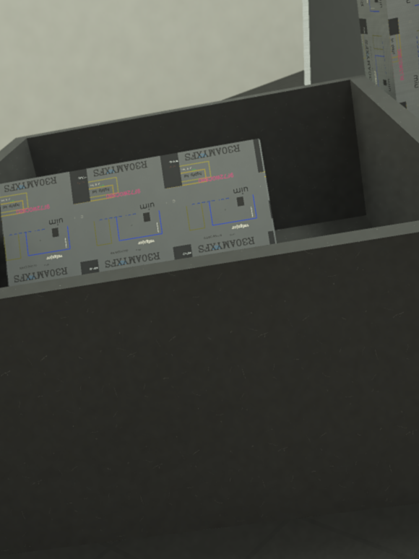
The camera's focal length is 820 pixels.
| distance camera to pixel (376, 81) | 70 cm |
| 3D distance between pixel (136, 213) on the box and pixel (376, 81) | 29 cm |
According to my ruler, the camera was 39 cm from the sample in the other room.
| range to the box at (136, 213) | 52 cm |
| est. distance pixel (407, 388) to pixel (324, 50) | 97 cm |
